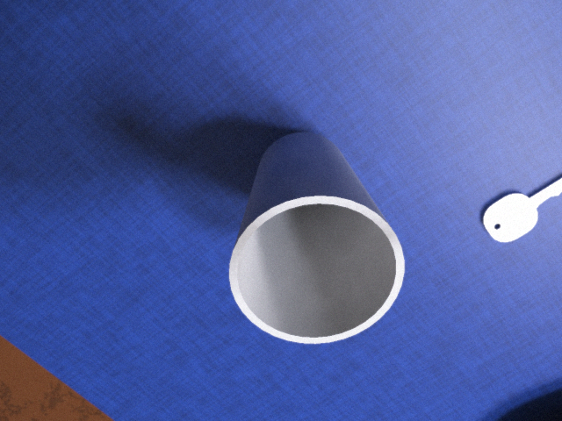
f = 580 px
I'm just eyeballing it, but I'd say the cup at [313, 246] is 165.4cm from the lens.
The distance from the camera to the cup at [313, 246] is 27.8cm.
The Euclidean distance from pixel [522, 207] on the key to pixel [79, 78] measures 23.5cm.
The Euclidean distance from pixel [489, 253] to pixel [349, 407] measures 13.7cm.
